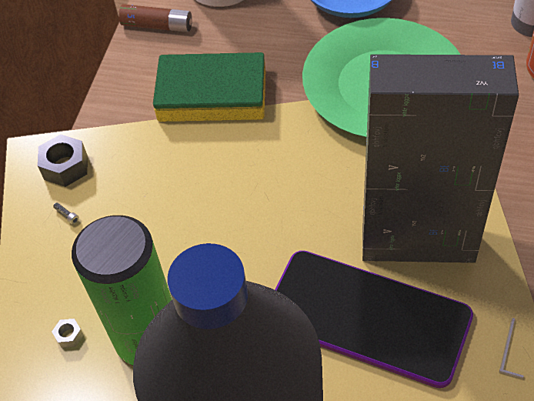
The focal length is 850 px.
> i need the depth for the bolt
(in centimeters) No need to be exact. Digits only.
72
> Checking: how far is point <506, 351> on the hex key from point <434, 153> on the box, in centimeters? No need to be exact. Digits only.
17
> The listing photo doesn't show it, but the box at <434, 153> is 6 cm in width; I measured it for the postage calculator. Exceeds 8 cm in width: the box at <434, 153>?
No.
